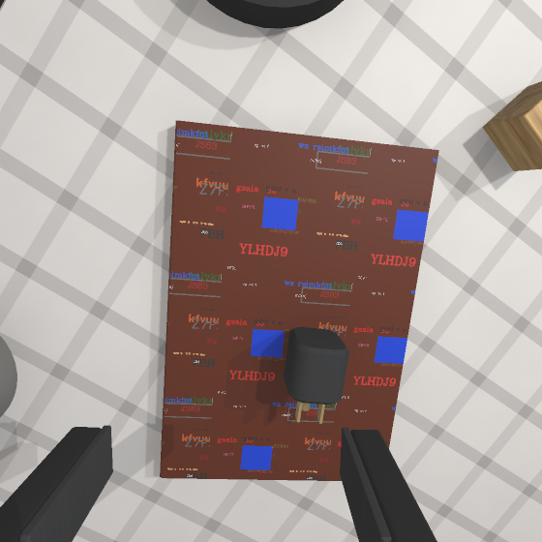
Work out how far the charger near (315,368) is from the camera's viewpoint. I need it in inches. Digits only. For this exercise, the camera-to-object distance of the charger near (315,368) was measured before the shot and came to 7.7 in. 7.7
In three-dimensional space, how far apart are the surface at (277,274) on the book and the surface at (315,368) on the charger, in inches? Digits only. 2.2
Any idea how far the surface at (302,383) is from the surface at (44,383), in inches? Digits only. 6.2
